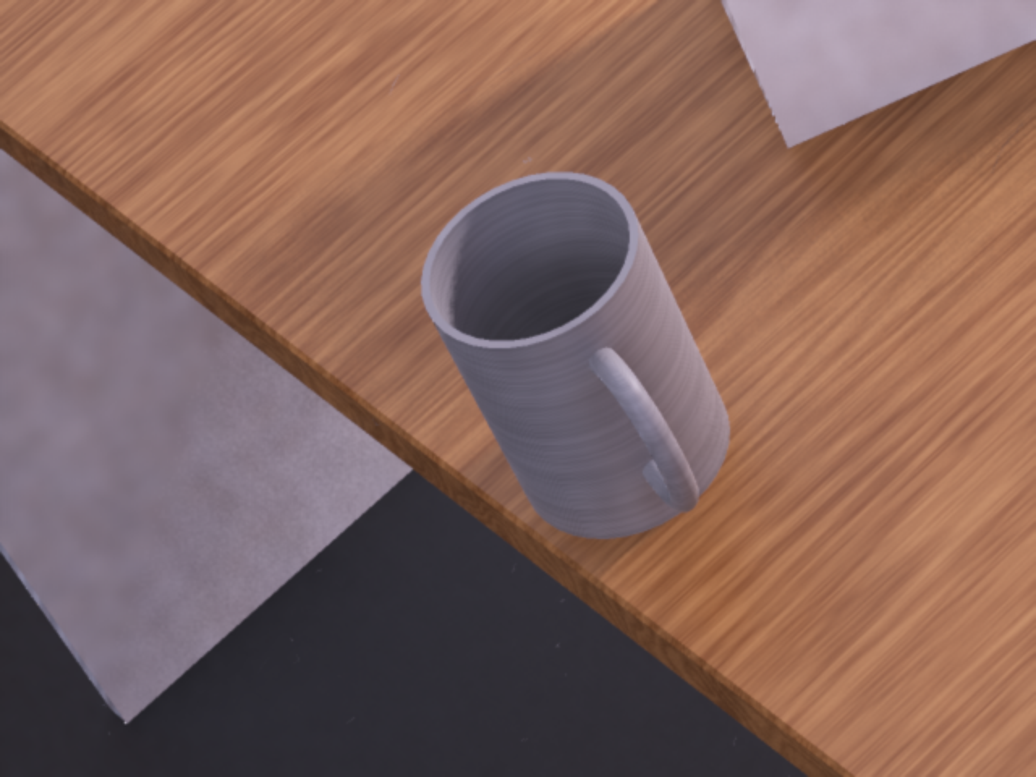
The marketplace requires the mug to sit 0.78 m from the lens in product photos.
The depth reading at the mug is 1.4 m.
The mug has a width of 0.08 m.
